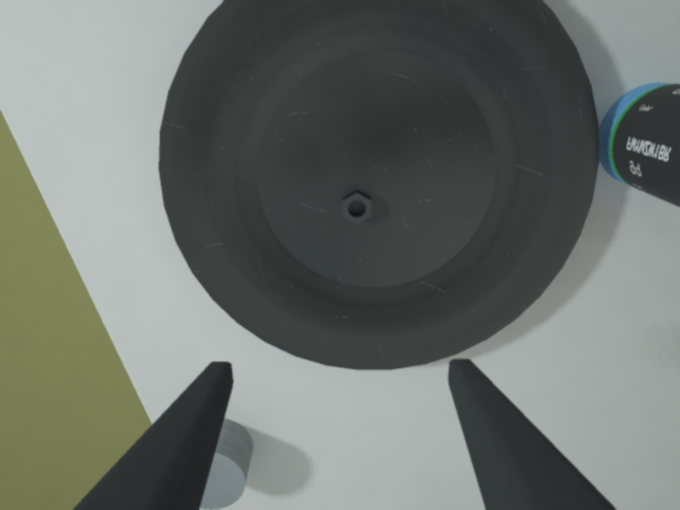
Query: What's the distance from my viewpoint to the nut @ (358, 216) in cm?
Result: Approximately 29 centimetres.
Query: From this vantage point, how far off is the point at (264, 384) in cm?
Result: Approximately 34.3 centimetres.
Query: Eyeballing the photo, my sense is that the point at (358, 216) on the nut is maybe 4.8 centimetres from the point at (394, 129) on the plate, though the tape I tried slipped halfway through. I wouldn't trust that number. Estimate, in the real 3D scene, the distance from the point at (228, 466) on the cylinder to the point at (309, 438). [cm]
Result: Approximately 6.1 centimetres.
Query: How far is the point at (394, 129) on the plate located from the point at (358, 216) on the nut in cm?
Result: Approximately 5.2 centimetres.
